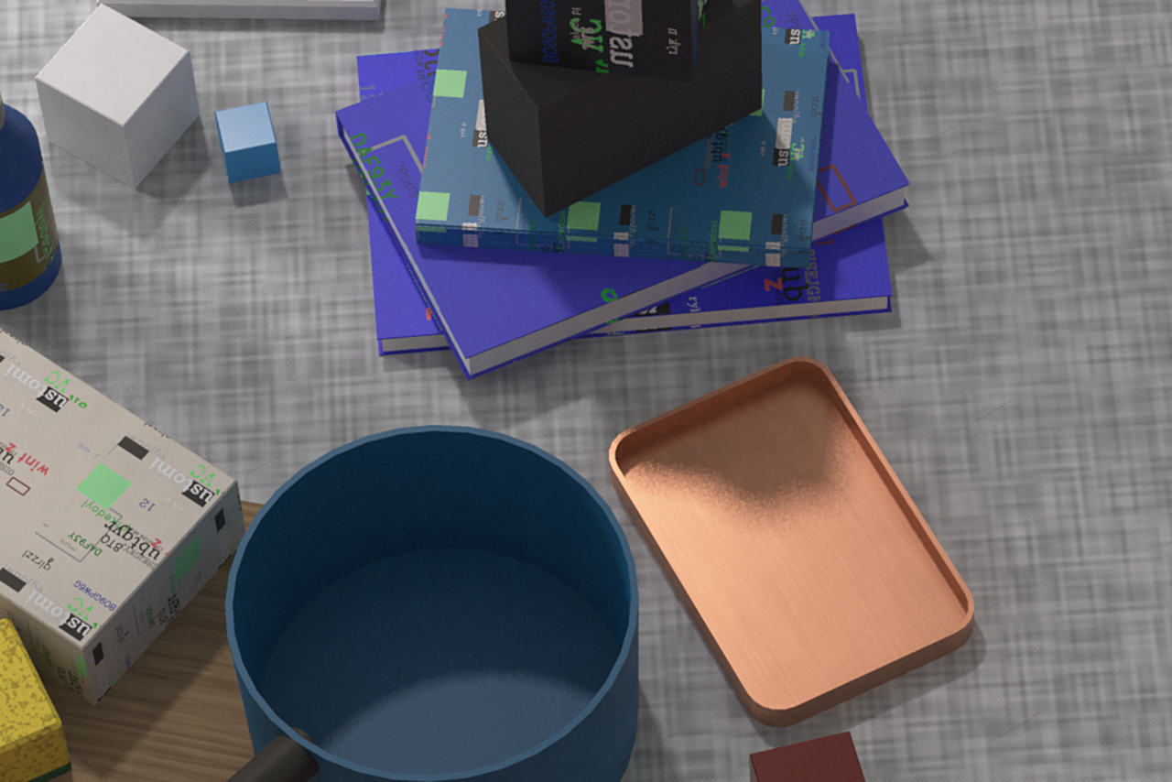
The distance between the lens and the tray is 7.8 ft.
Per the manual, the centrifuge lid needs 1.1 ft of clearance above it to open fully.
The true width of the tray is 0.4 ft.
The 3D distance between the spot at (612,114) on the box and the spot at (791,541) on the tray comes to 0.7 ft.
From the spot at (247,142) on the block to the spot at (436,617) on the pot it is 0.8 ft.
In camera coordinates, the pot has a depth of 7.7 ft.
